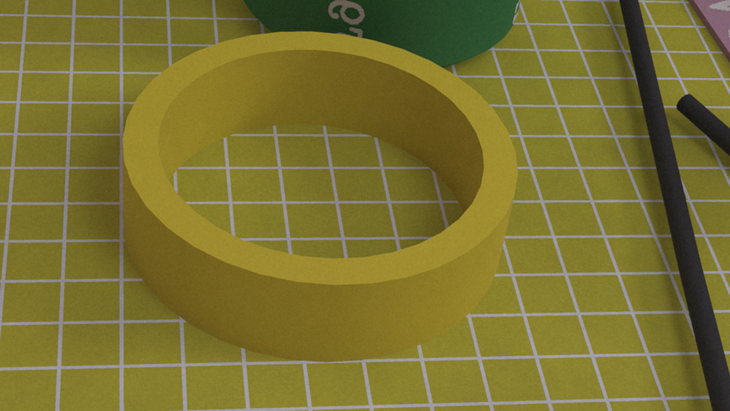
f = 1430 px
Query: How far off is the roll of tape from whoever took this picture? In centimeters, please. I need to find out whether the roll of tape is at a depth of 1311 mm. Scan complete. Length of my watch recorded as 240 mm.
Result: 30.1 centimeters
